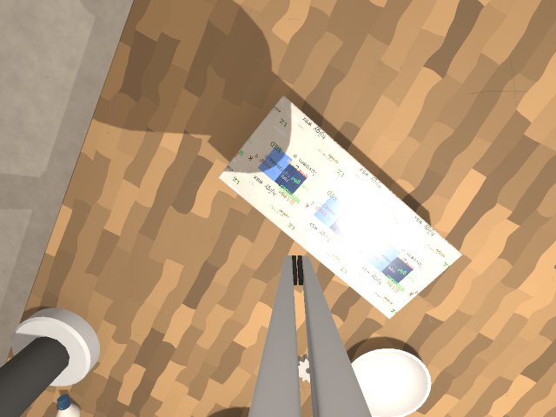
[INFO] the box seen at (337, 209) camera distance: 24 cm
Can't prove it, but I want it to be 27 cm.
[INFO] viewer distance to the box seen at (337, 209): 24 cm
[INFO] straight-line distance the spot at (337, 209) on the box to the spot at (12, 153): 126 cm
